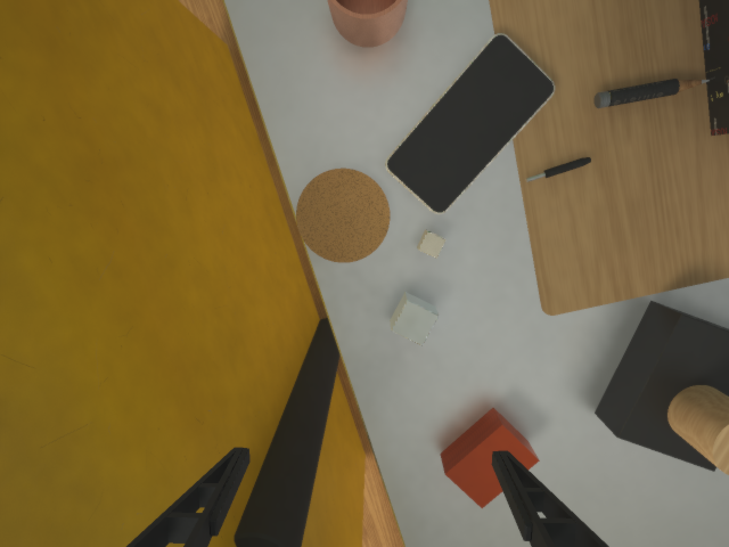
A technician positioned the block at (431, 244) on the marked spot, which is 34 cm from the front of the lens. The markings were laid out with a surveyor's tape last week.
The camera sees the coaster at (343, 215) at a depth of 35 cm.
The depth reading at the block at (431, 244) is 34 cm.
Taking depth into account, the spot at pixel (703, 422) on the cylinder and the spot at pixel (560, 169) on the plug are 19 cm apart.
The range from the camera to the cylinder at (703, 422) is 30 cm.
